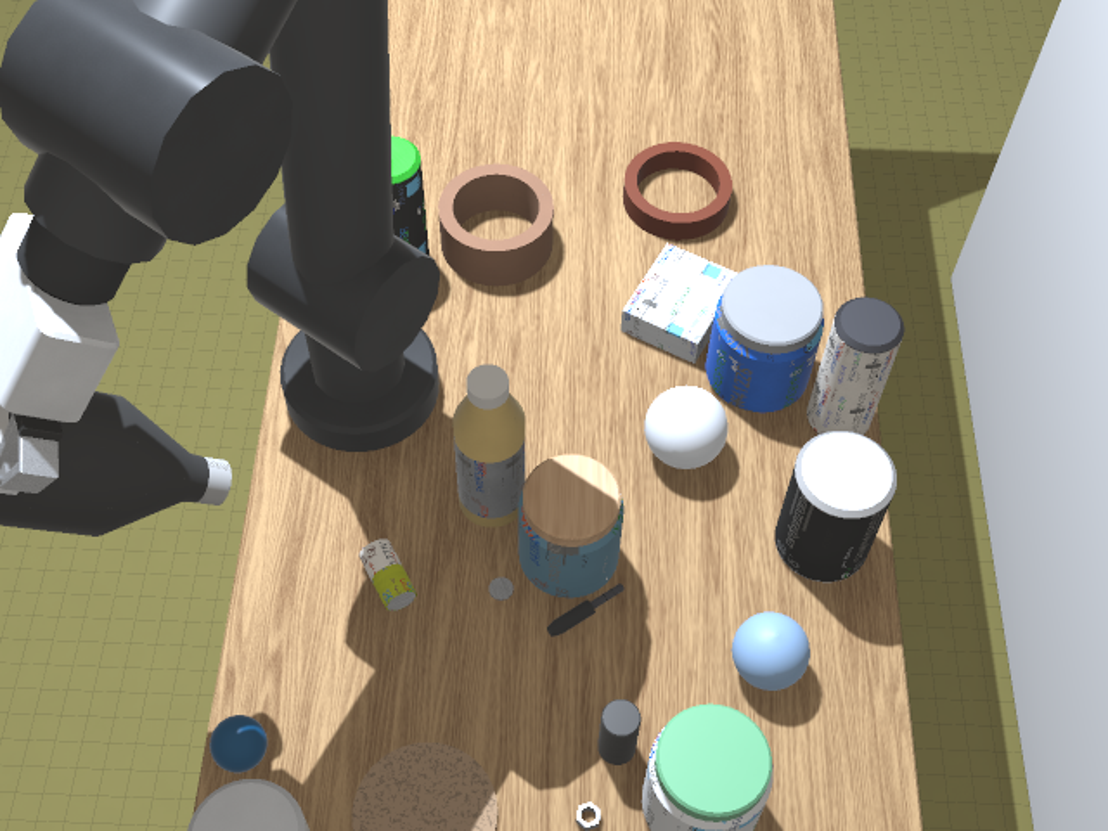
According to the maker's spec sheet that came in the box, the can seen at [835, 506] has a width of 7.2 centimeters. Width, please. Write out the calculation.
Real size ≈ 7.2 cm (from the question)
There's nothing to calculate: the width is 7.2 cm.
